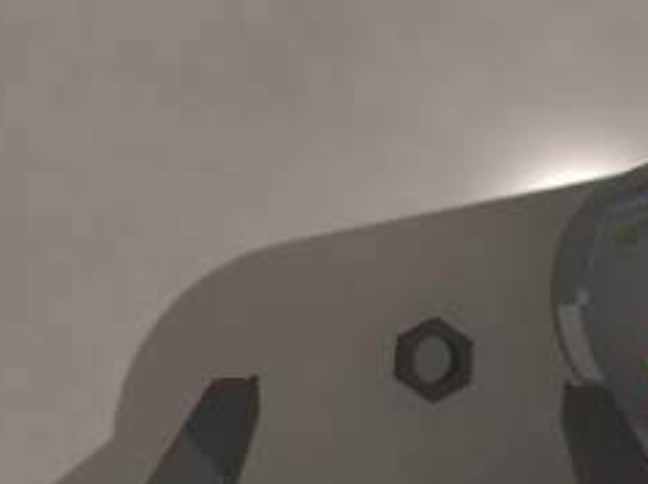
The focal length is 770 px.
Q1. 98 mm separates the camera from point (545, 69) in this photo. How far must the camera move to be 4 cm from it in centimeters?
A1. 5.8 cm

